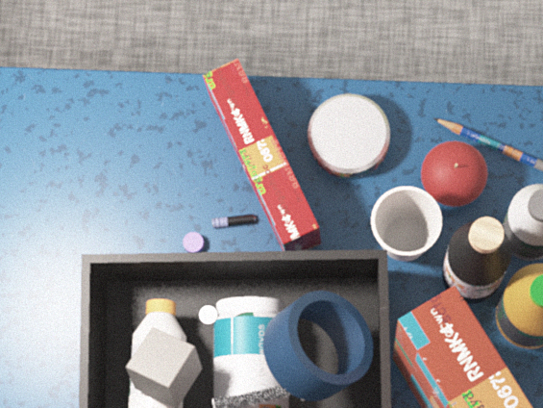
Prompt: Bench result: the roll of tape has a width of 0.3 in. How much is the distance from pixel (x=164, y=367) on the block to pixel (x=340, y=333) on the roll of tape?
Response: 0.6 ft

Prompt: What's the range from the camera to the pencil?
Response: 5.8 ft

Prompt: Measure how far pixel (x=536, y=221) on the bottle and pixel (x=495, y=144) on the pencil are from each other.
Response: 0.5 ft

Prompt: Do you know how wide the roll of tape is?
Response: About 0.3 ft, going by the photo. Is 0.3 in a typo?

